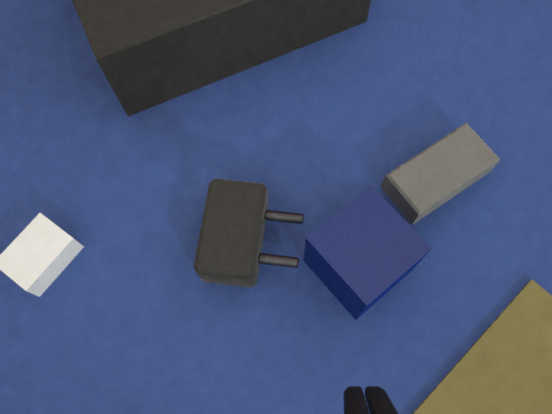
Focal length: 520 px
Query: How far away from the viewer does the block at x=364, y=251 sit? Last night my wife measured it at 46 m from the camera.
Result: It looks closer to 0.187 m, so I'd double-check that 46 m.
